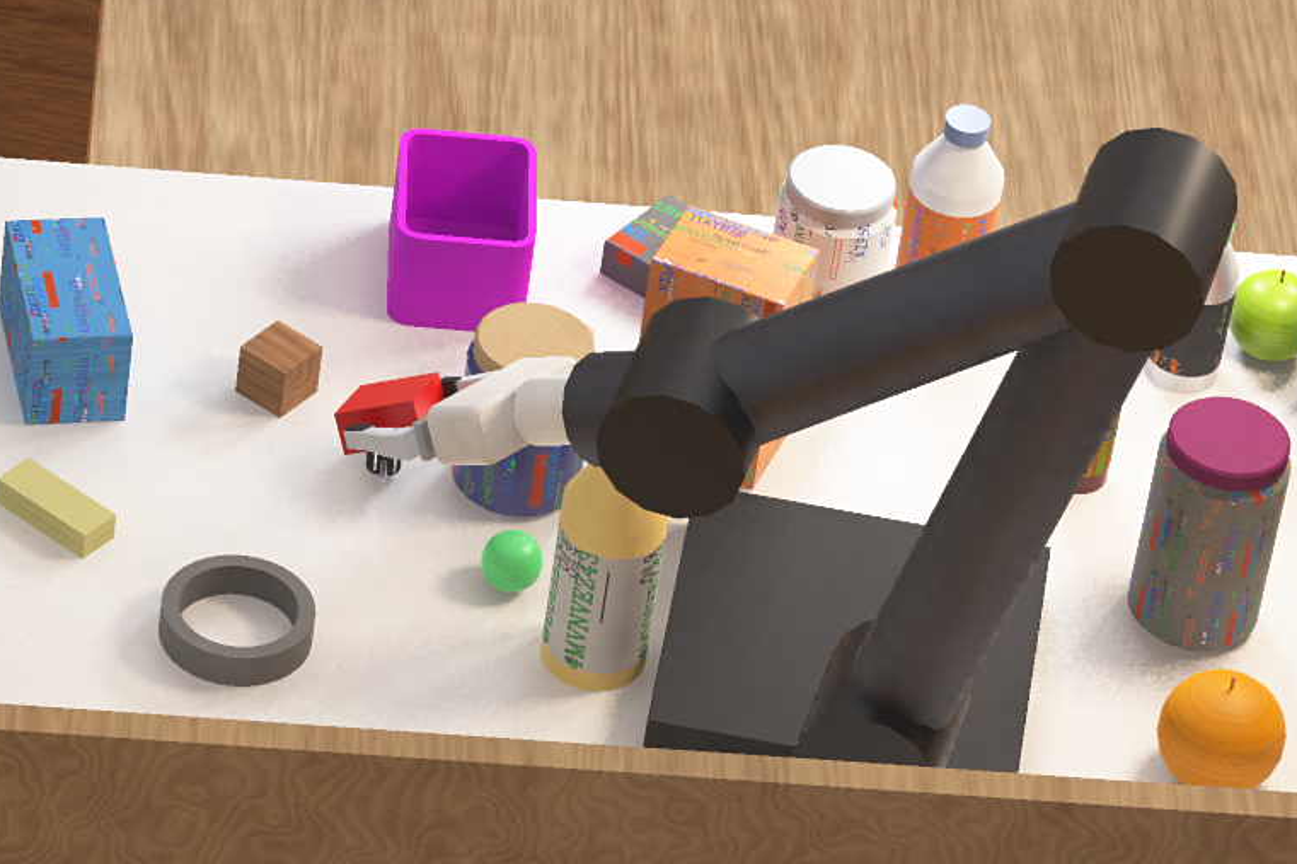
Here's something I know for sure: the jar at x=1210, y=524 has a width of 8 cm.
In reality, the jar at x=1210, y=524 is 8 cm wide.
